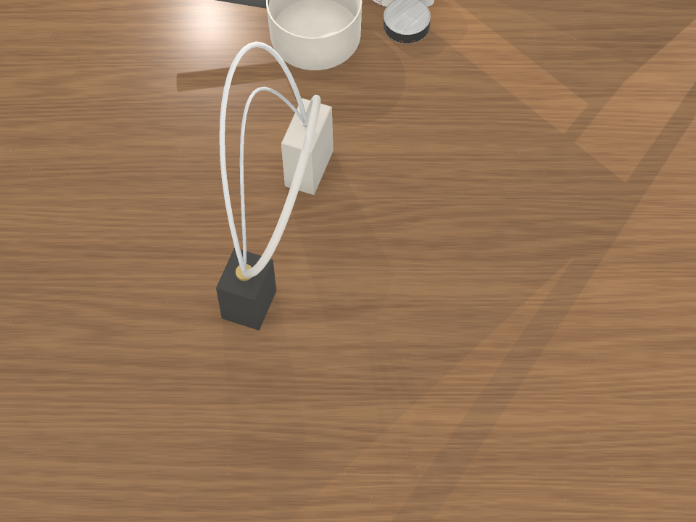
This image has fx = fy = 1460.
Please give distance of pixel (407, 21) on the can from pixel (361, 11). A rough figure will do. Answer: 0.1 m
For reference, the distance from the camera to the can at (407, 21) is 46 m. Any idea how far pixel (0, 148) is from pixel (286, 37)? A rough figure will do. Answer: 0.5 m
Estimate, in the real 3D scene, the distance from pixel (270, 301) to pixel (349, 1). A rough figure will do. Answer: 0.6 m
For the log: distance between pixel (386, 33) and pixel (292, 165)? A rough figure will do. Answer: 0.4 m
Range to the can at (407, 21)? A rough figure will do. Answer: It looks closer to 2.6 m, so I'd double-check that 46 m.
